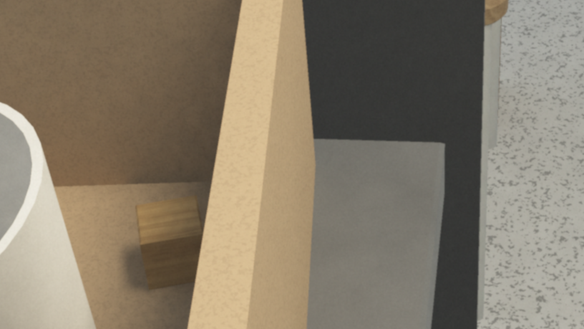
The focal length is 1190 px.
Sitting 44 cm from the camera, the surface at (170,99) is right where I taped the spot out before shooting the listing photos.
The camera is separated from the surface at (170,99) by 44 cm.
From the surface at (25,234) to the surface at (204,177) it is 19 cm.
